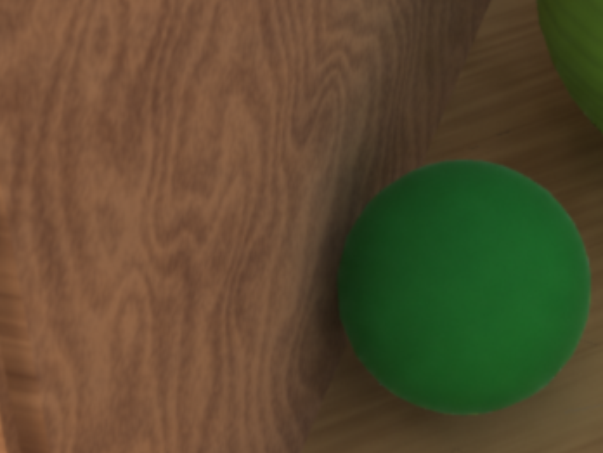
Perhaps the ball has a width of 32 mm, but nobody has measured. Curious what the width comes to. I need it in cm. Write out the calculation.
Depth ≈ 48.9 cm
Endpoints: (338, 287), (590, 287)
Apparent size = 590 - 338 = 252 px
Focal length ≈ 2950 px
Real size = depth * apparent size / focal length = 48.9 * 252 / 2950 = 4.2 cm
